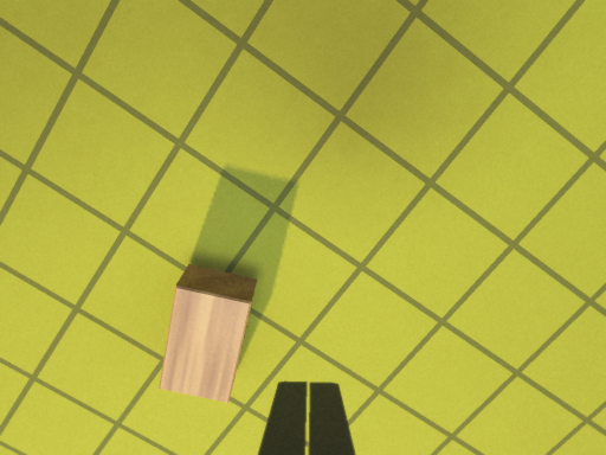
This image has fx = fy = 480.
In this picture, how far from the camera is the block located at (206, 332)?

Approximately 8.4 inches.

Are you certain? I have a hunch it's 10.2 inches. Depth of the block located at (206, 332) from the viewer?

Approximately 8.4 inches.

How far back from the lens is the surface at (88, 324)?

Approximately 9.5 inches.

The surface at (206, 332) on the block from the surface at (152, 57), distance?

Approximately 4.7 inches.

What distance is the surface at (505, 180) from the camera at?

Approximately 8.5 inches.

